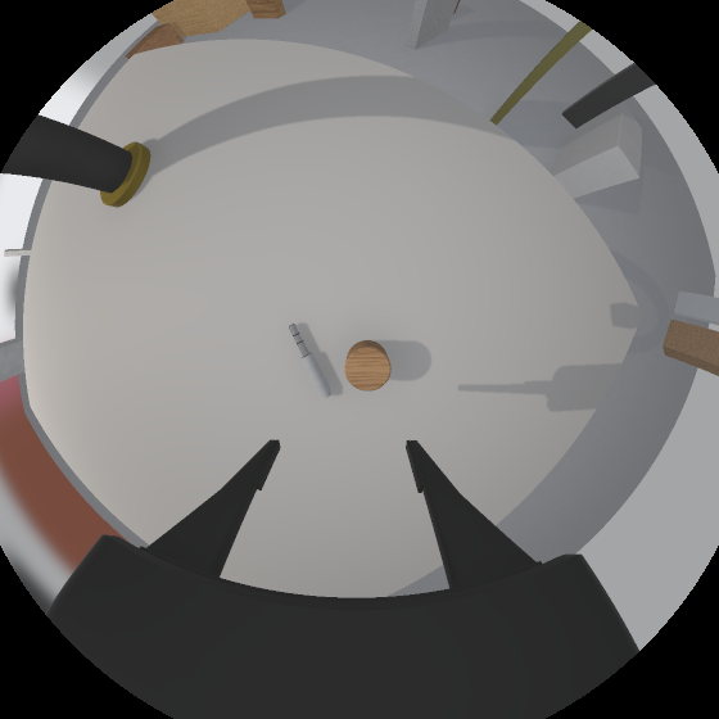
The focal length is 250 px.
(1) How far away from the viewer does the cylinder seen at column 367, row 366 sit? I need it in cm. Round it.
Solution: 19cm
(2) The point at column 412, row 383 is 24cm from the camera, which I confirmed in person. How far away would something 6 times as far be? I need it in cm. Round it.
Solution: 144cm
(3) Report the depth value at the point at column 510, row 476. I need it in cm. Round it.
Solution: 28cm
